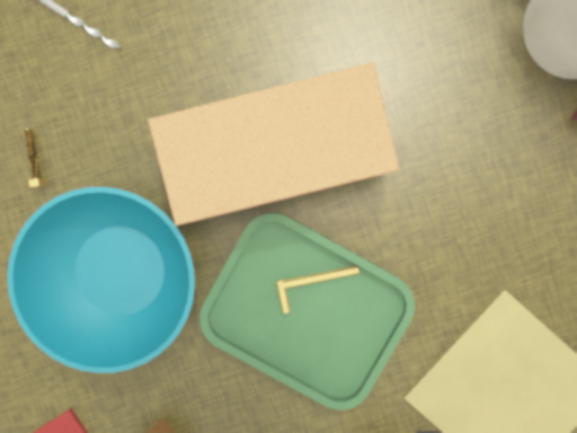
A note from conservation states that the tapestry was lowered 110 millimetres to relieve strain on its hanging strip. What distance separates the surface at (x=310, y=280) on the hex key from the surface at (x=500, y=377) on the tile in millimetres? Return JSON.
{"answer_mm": 139}
